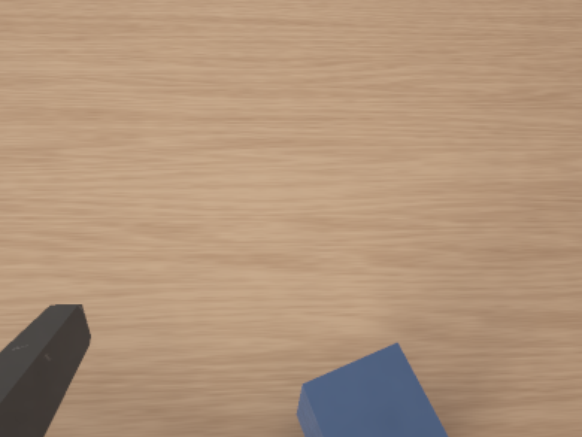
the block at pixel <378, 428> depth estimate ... 13.5 centimetres.
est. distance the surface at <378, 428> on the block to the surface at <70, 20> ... 32.8 centimetres.
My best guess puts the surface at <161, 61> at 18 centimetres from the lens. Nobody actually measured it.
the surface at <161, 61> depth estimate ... 29.8 centimetres.
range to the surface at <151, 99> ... 27.9 centimetres.
